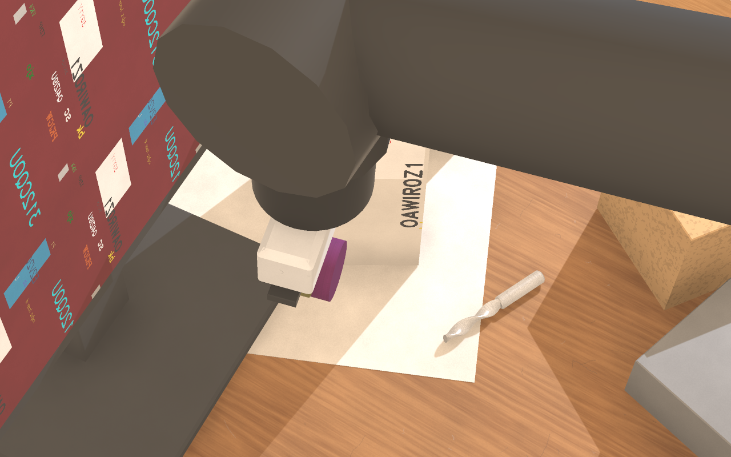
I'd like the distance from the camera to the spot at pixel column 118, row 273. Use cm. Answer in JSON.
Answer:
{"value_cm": 93}
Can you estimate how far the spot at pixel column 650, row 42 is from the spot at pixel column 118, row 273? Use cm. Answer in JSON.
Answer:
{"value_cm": 49}
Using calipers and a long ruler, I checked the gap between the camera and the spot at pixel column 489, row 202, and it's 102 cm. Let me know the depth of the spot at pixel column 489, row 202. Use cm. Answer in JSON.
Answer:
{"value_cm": 102}
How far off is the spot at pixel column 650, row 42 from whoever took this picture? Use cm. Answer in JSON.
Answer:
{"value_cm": 53}
